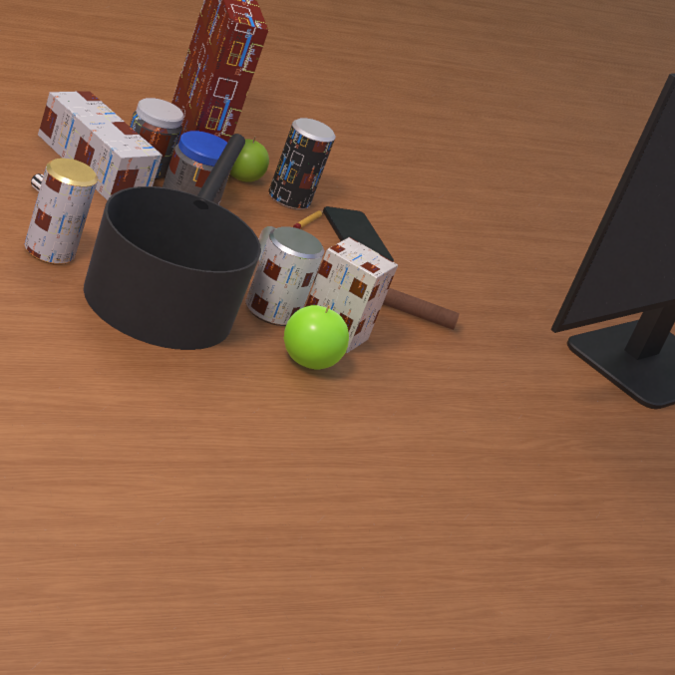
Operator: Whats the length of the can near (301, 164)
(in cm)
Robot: 13 centimeters.
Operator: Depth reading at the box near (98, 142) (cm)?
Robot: 235 centimeters.
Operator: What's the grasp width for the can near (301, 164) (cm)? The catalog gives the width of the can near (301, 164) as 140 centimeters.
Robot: About 6 centimeters, going by the photo. Is 140 centimeters a typo?
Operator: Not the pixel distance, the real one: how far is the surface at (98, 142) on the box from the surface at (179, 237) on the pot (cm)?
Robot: 23 centimeters.
